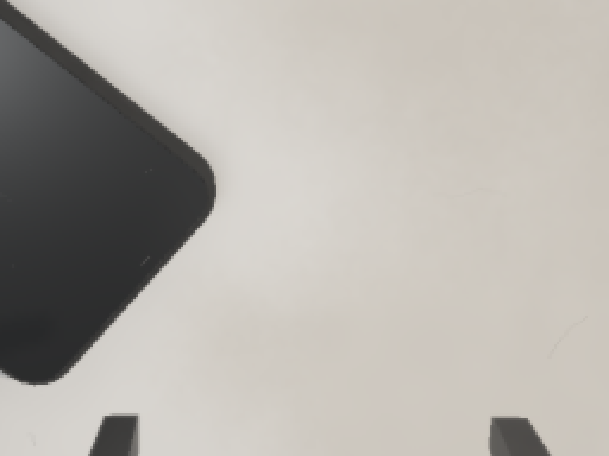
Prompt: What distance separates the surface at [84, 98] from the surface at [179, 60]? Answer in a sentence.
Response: In the real scene, the surface at [84, 98] and the surface at [179, 60] are separated by 22 millimeters, point to point.

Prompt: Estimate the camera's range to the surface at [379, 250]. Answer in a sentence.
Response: The surface at [379, 250] sits 238 millimeters from the camera.

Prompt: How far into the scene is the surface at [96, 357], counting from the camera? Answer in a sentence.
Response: The distance from the camera to the surface at [96, 357] is 243 millimeters.

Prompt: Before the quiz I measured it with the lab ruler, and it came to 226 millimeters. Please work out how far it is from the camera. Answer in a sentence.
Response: The camera is separated from the surface at [96, 357] by 226 millimeters.

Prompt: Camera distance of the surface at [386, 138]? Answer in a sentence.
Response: The range from the camera to the surface at [386, 138] is 211 millimeters.

